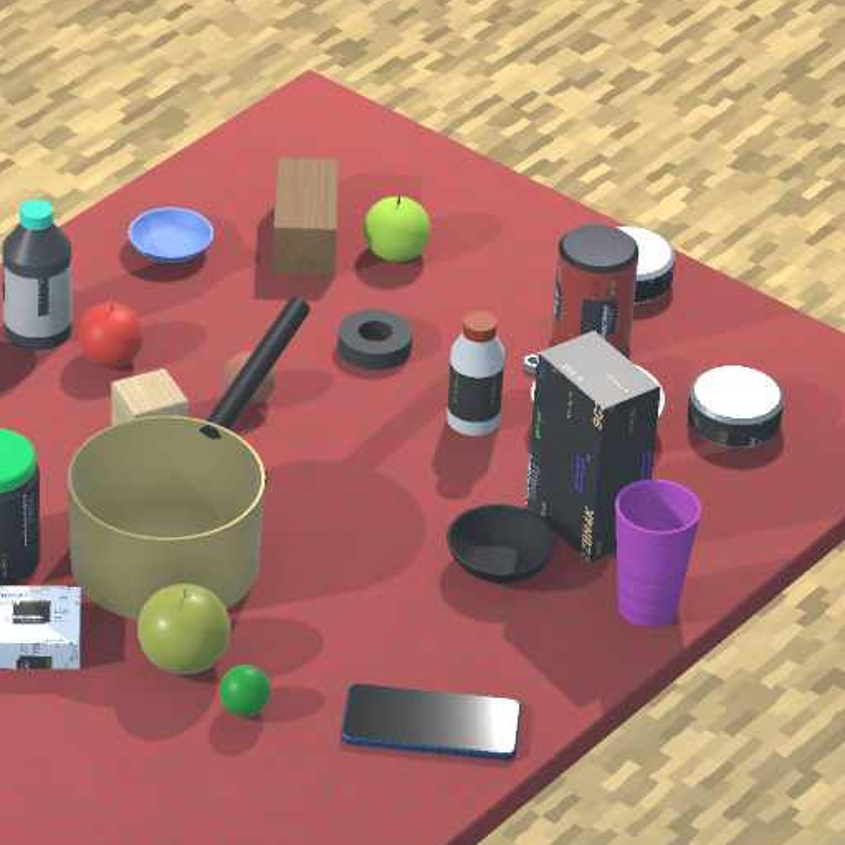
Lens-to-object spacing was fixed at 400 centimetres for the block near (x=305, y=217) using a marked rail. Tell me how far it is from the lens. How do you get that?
Depth = 400.0 cm (given)
So the depth is 400.0 cm.
